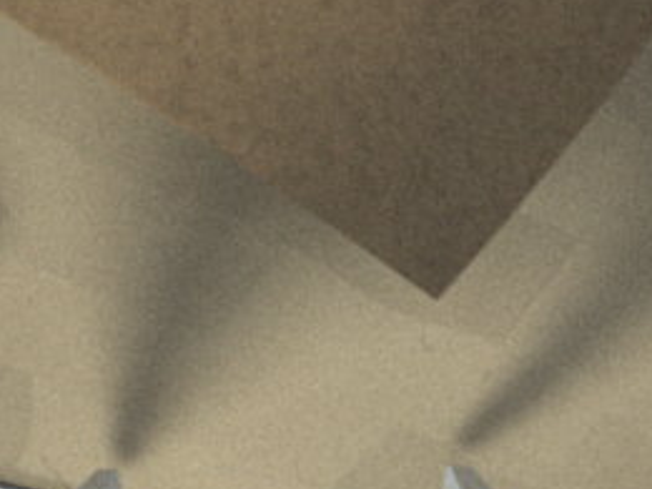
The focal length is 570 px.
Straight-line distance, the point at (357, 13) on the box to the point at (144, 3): 0.022 meters.
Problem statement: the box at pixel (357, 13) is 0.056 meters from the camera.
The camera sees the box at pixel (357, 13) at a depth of 0.056 meters.
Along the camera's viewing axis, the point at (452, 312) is 0.108 meters out.
